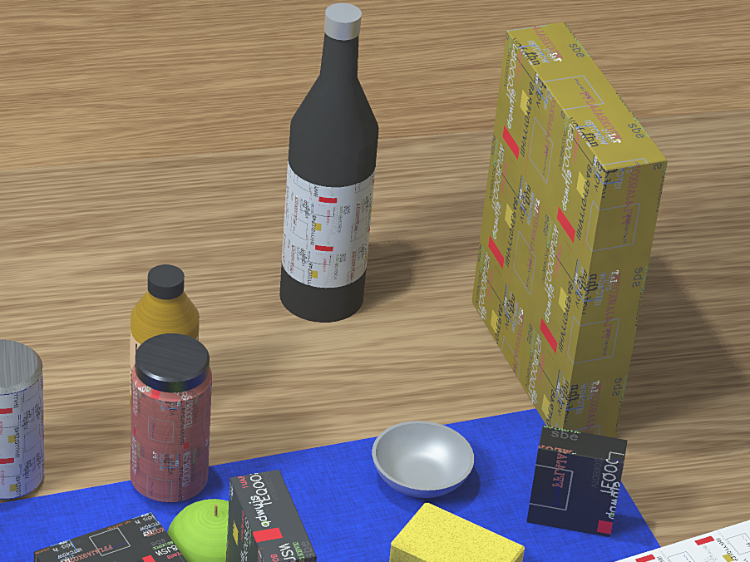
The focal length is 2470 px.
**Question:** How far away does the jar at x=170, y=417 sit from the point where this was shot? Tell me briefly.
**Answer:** It's roughly 1.95 meters from the lens.

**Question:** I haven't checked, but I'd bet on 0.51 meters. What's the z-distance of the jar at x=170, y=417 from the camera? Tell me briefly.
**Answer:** The jar at x=170, y=417 sits about 1.95 meters away.

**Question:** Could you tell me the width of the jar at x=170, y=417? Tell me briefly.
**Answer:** I'd put it at 0.06 meters.

